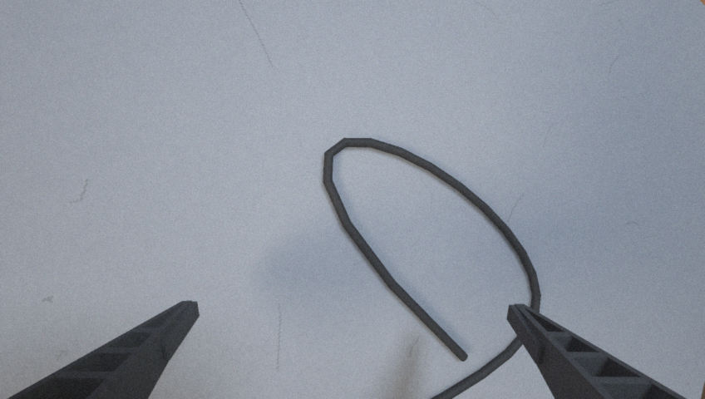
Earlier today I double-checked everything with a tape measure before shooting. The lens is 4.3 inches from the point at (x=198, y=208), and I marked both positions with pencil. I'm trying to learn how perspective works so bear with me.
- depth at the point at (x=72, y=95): 4 inches
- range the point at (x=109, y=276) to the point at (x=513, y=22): 7.1 inches
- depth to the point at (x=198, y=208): 4.3 inches
